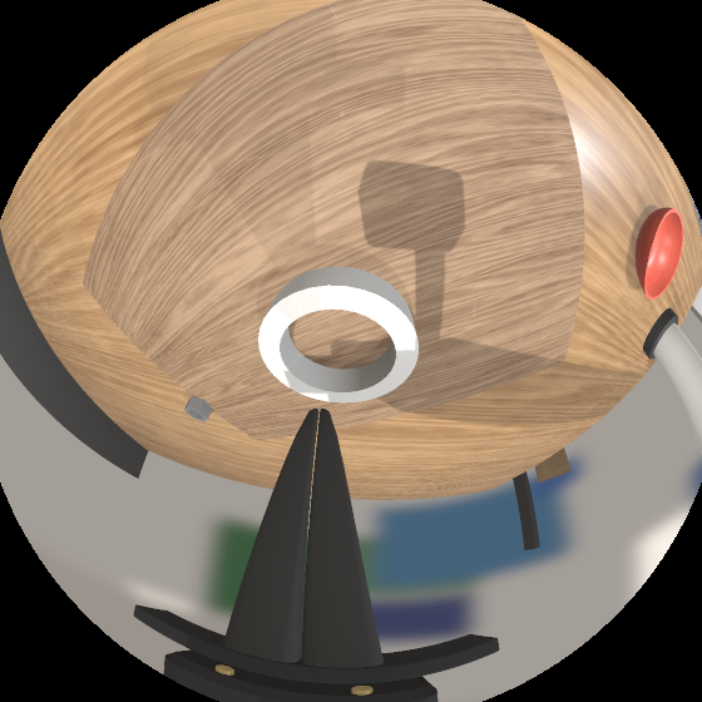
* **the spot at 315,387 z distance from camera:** 174 millimetres.
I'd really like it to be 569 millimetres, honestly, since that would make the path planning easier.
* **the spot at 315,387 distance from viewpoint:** 174 millimetres.
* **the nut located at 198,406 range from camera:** 240 millimetres.
